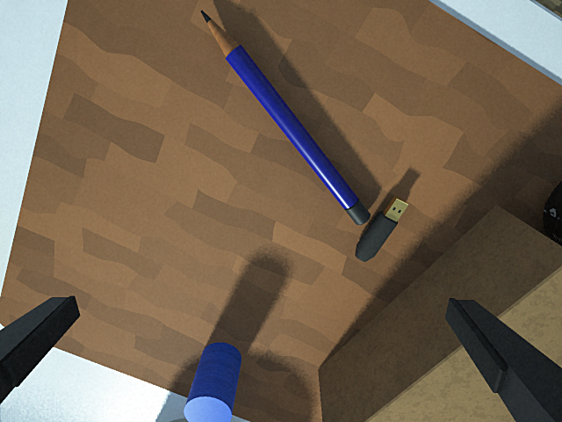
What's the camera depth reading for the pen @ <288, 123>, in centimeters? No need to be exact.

It's roughly 17 centimeters from the lens.

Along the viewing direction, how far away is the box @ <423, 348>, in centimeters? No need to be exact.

Looks like 18 centimeters.

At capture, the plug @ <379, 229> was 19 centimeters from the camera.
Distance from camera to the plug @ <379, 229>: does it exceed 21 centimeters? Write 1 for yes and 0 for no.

0

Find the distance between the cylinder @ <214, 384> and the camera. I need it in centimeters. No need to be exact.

The depth is 21 centimeters.

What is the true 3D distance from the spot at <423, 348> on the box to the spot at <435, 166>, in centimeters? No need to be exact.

Straight line: 10 centimeters.

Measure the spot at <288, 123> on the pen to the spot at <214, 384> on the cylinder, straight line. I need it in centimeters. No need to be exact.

16 centimeters

